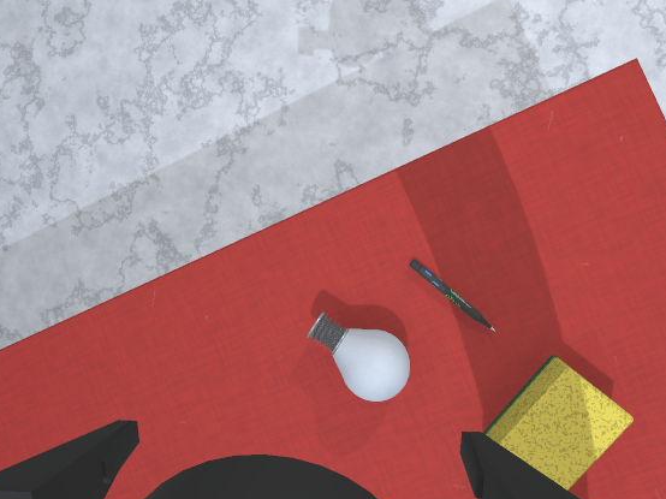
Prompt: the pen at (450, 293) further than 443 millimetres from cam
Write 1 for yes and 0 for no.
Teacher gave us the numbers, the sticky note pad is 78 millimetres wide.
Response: 0

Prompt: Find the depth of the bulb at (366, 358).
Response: 324 millimetres

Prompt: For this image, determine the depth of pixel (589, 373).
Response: 348 millimetres

